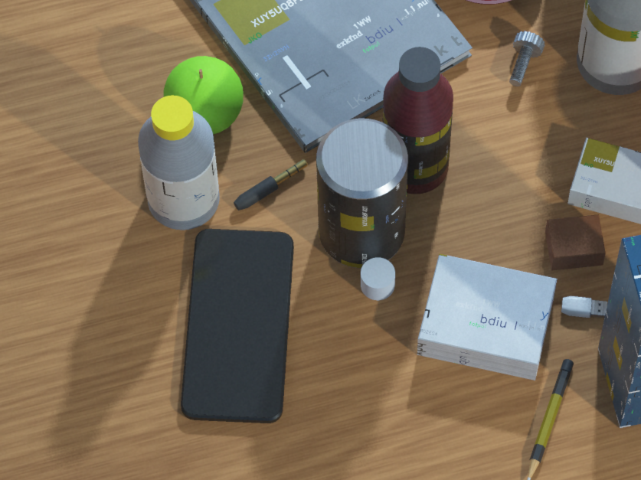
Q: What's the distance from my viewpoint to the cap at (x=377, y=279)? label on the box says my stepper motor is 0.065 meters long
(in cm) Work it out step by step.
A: Physical size ≈ 2.5 cm
Edges: (361, 278), (394, 278)
Size in pixels = 394 - 361 = 33 px
Focal length ≈ 2470 px
Depth = focal length * physical size / size in pixels = 2470 * 2.5 / 33 = 187.1 cm
